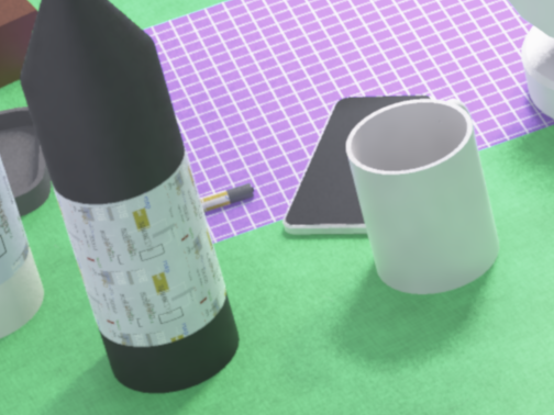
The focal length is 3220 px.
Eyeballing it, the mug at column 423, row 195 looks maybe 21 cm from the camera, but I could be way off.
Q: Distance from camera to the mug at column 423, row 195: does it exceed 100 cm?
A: yep
